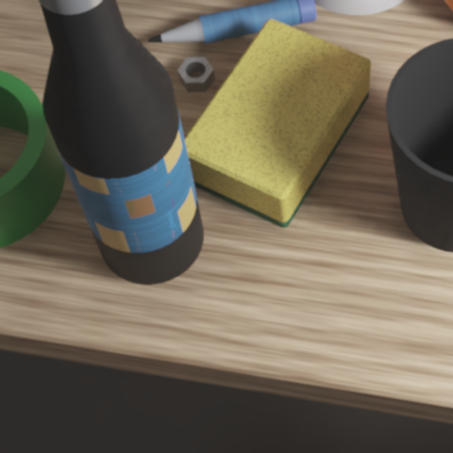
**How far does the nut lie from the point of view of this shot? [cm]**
It's roughly 65.4 cm from the lens.

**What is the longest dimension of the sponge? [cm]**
It comes to about 11.2 cm.

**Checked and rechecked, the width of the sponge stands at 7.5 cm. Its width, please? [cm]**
I'll go with the given 7.5 cm.

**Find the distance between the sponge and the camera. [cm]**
The camera is 59.7 cm from the sponge.

